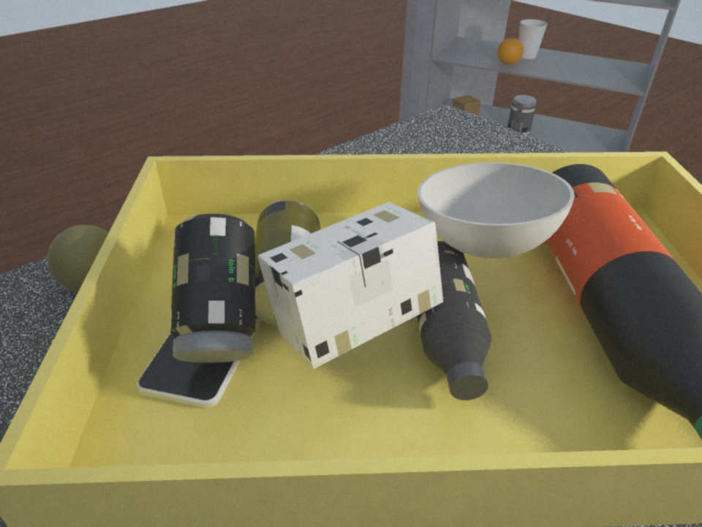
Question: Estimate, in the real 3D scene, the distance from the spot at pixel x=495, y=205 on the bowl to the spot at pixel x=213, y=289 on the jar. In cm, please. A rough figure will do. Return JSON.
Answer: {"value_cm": 30}

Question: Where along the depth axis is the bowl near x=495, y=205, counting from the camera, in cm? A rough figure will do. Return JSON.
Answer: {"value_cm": 57}

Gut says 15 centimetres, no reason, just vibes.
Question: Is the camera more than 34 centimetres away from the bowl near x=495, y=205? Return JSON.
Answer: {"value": true}

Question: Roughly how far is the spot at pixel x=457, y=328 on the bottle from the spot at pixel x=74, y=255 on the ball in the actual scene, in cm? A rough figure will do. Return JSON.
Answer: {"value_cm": 35}

